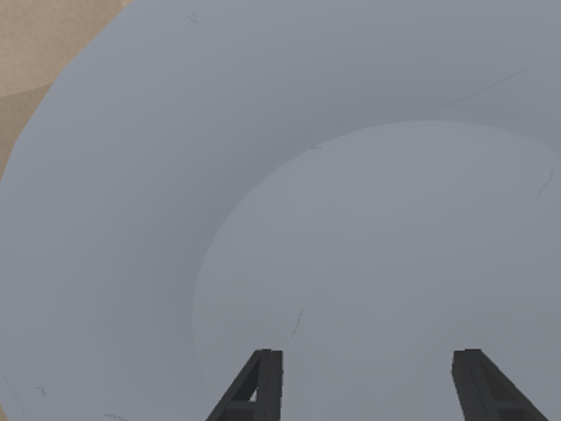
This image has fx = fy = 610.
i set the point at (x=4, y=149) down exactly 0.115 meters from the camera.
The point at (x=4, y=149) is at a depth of 0.115 meters.
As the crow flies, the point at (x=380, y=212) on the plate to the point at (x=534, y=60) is 0.037 meters.
